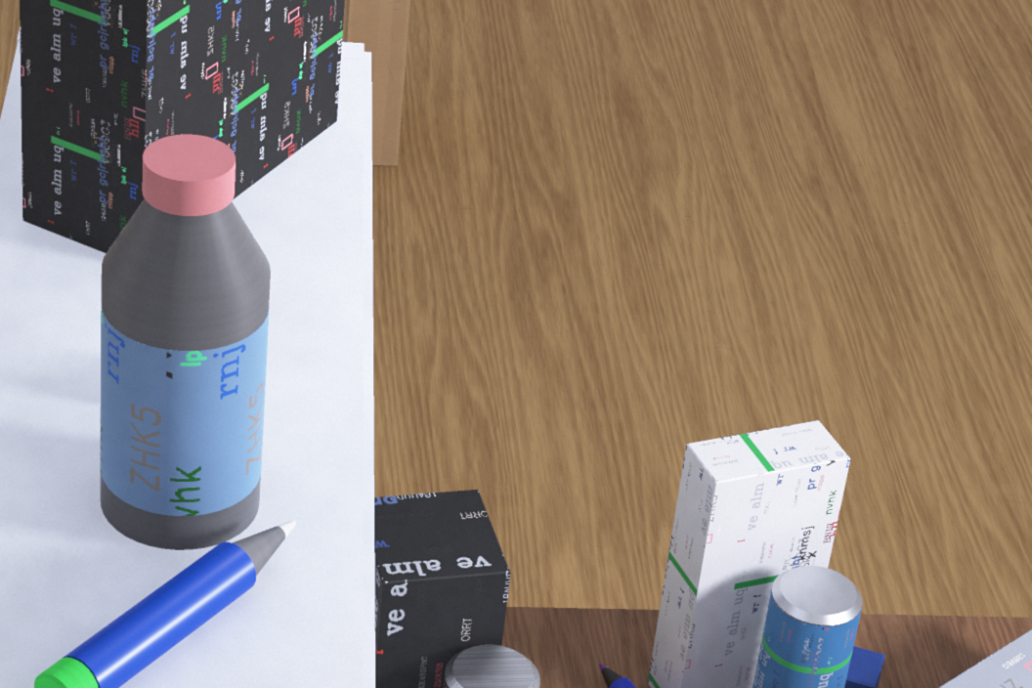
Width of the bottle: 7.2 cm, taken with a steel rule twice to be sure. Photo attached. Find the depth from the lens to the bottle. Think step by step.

Physical span ≈ 7.2 cm, as given
Edge pixels: (101, 340), (267, 344)
Span in pixels = √((267 - 101)² + (344 - 340)²) = 166 px
Focal length ≈ 2630 px
Distance = focal length · physical span / span in pixels = 2630 · 7.2 / 166 = 114.1 cm
